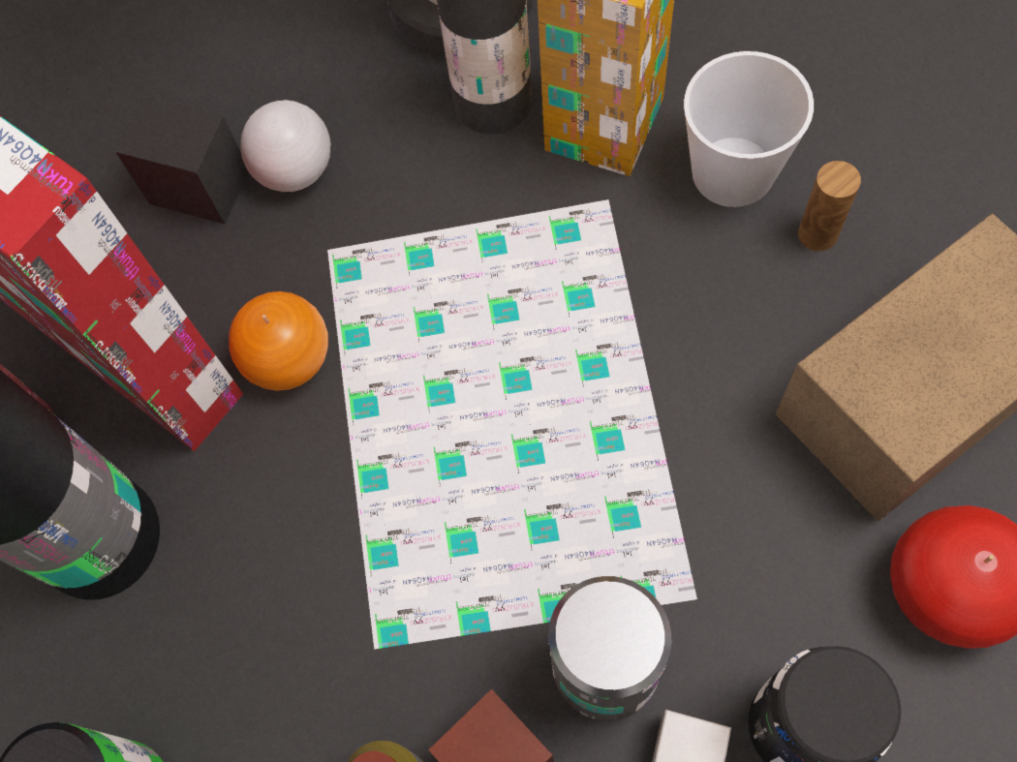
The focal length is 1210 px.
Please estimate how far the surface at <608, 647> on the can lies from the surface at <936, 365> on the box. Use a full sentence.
A straight line from the surface at <608, 647> on the can to the surface at <936, 365> on the box would be 26cm long.
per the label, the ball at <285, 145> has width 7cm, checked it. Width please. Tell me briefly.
In reality, the ball at <285, 145> is 7cm wide.
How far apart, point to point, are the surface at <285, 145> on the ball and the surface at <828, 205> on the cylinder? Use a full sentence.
Going straight from the surface at <285, 145> on the ball to the surface at <828, 205> on the cylinder covers 41cm.
